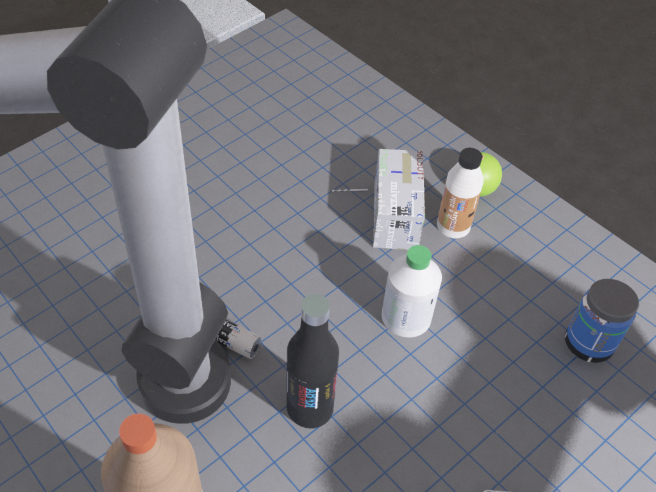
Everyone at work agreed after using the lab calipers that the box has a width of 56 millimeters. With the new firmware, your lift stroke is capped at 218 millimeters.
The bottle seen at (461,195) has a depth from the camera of 902 millimeters.
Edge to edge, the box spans 56 millimeters.
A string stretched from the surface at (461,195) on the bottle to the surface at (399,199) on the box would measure 69 millimeters.
